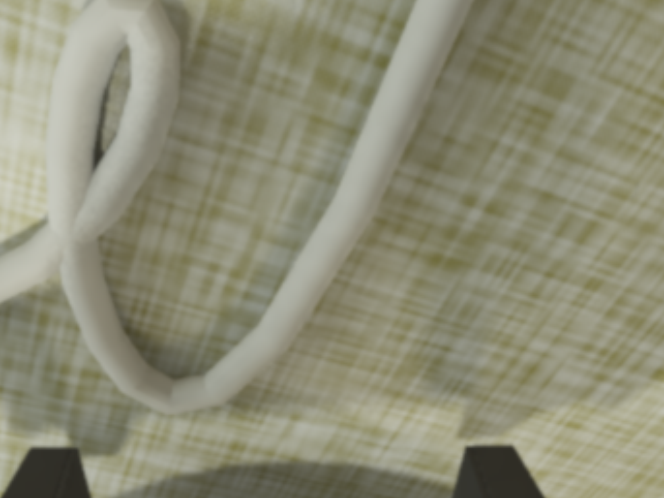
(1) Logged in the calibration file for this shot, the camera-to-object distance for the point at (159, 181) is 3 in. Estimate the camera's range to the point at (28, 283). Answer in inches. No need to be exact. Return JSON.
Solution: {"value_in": 3}
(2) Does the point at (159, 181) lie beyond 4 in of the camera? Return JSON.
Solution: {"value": false}
